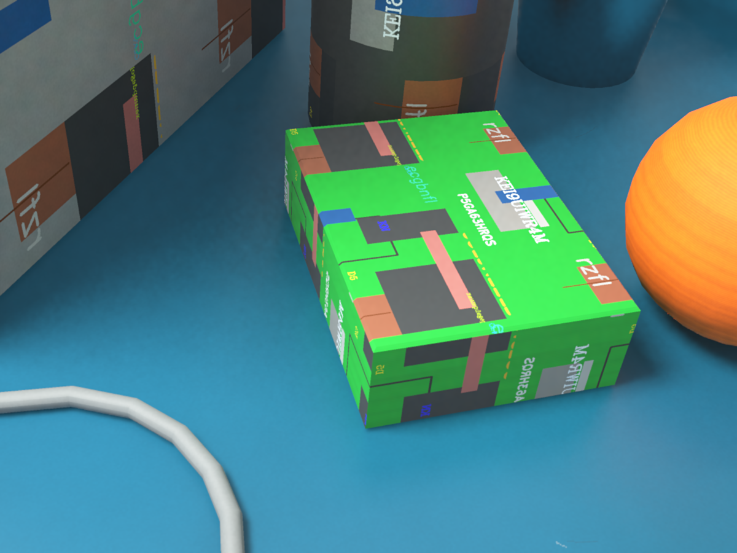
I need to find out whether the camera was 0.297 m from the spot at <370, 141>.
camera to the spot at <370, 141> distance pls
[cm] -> Its depth is about 26.7cm.
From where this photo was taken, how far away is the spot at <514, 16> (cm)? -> Roughly 39.8cm from the viewpoint.
